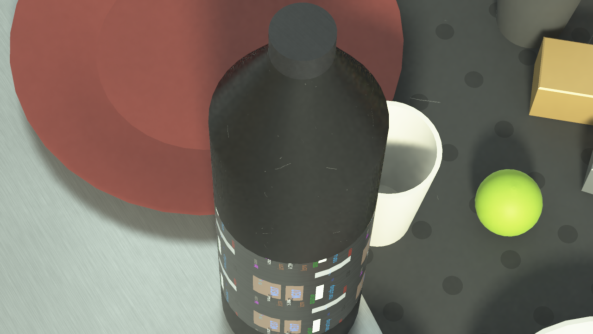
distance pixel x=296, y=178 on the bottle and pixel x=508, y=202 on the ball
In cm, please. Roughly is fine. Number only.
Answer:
26
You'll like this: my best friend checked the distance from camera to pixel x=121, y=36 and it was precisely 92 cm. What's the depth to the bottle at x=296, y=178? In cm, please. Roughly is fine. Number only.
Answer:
62
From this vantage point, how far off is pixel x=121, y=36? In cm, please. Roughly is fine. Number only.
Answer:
92
